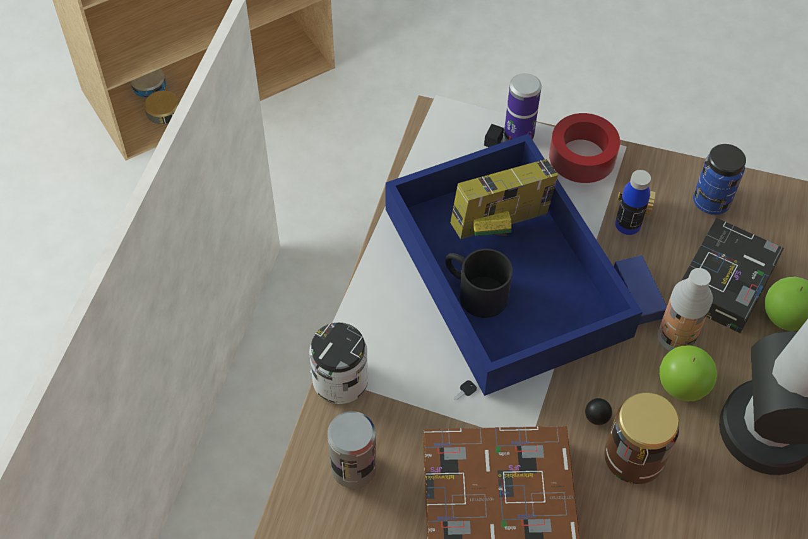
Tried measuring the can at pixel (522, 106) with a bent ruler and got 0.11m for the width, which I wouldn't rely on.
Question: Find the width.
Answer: 0.05m.

